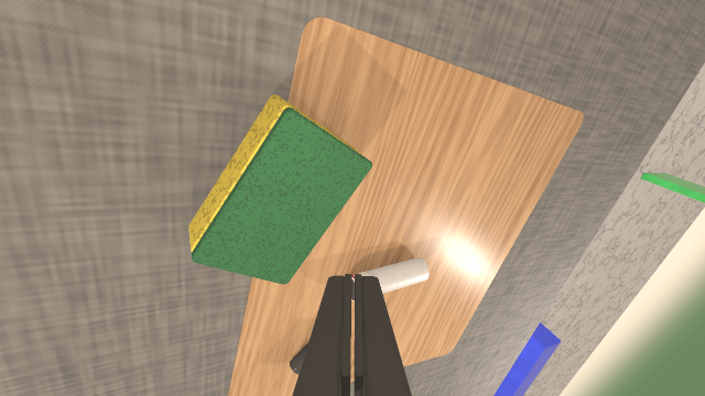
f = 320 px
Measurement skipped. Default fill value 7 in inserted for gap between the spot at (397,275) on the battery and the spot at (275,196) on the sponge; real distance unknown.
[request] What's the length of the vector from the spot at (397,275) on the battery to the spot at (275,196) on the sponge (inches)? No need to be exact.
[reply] 6 in
